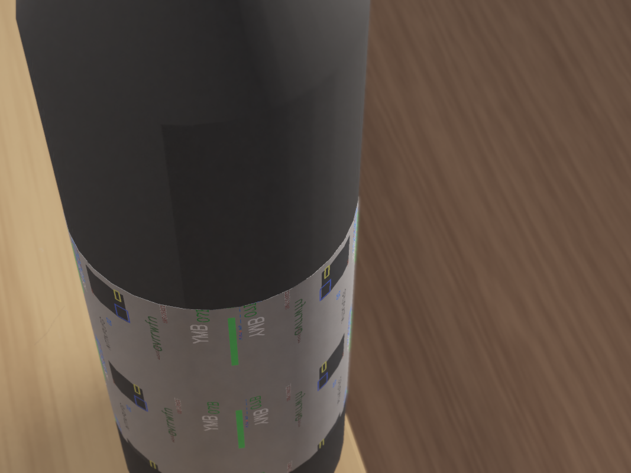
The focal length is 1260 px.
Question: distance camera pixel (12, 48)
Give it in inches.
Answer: 24.6

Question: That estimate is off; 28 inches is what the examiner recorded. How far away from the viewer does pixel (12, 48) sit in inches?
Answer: 28

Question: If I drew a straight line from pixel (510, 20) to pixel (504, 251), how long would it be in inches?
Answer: 18.2

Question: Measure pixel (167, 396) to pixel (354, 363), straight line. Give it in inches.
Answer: 48.1

